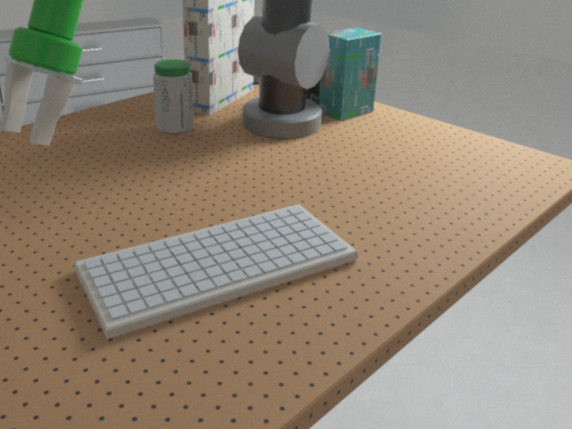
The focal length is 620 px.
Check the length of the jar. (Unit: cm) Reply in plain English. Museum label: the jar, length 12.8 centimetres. Using the given value, 12.8 cm.
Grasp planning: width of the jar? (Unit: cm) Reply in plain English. 6.4 cm
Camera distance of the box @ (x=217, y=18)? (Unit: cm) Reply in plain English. Depth: 111.9 cm.
